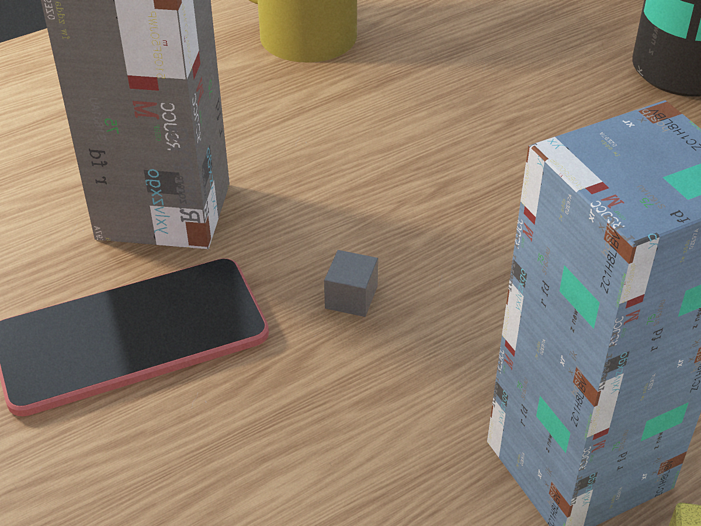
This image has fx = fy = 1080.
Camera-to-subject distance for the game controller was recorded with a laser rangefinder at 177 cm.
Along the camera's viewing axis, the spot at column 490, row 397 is 60 cm out.
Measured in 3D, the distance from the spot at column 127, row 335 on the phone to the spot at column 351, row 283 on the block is 13 cm.
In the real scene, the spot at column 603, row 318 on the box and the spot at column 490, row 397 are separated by 18 cm, point to point.
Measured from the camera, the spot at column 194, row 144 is 63 cm away.
